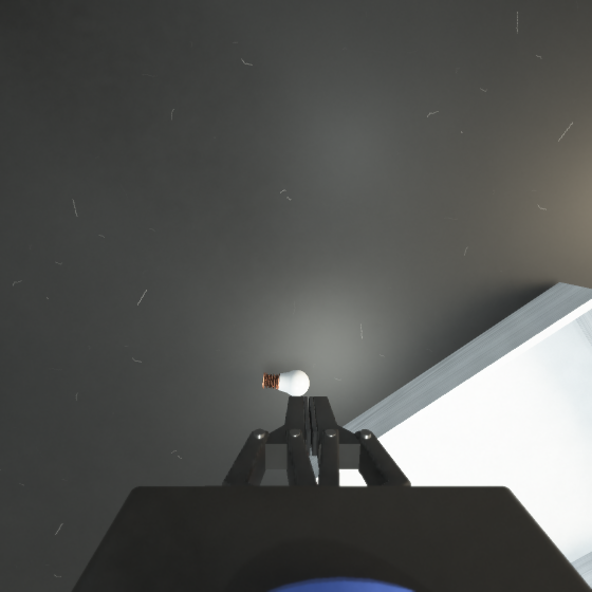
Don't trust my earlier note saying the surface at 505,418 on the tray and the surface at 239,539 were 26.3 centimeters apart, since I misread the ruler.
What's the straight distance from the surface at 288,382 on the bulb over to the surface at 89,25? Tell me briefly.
About 26.3 centimeters, straight-line.
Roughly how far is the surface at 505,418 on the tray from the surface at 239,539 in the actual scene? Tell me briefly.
About 25.5 centimeters.
